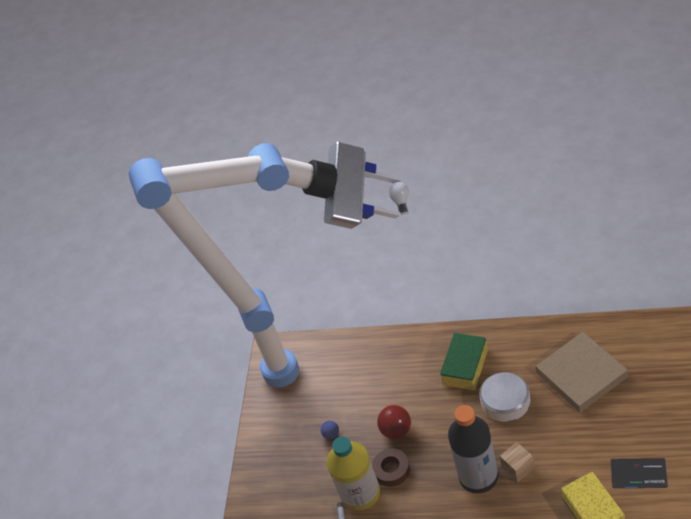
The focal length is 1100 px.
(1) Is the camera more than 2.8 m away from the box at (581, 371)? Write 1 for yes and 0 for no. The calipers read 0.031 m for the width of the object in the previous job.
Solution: 0
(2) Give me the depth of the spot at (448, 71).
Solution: 3.88 m
